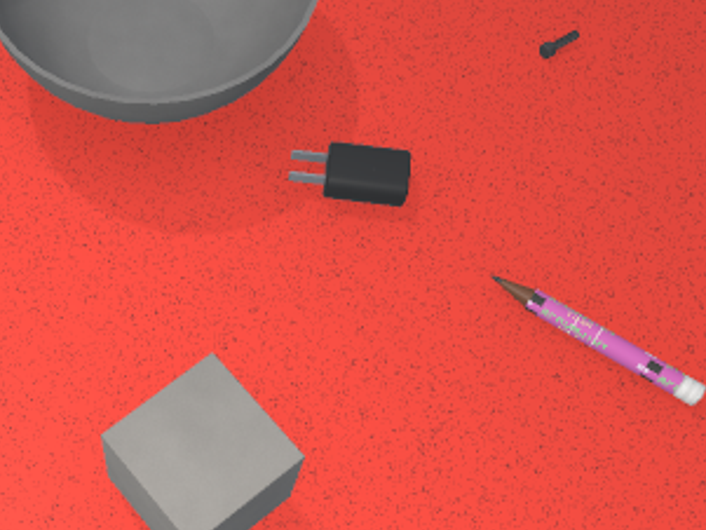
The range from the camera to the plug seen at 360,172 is 542 mm.
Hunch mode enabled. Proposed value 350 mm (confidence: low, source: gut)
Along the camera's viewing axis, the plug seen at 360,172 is 542 mm out.
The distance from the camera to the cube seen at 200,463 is 418 mm.
